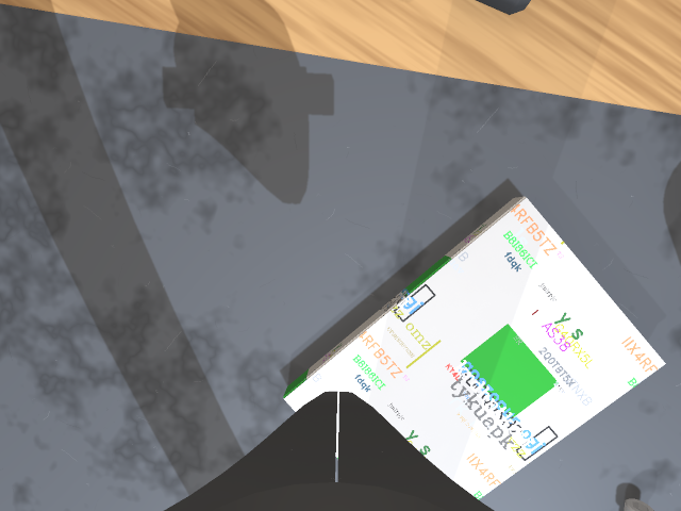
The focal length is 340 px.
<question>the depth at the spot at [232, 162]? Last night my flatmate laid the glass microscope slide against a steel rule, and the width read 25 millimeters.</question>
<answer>Around 219 millimeters.</answer>
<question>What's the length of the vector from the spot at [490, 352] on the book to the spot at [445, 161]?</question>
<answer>Around 121 millimeters.</answer>
